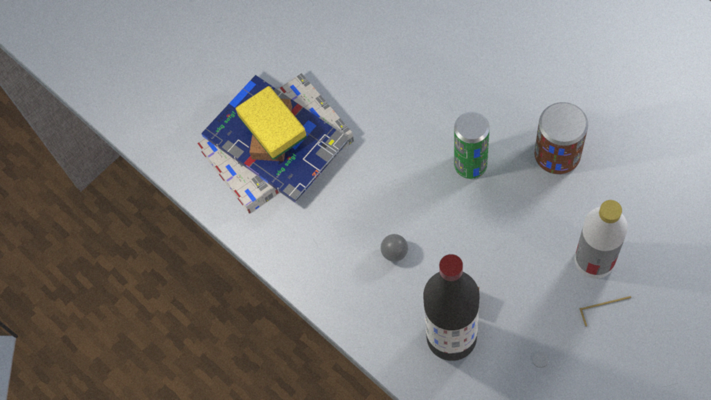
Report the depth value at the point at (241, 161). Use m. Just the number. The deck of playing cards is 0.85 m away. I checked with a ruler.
1.75
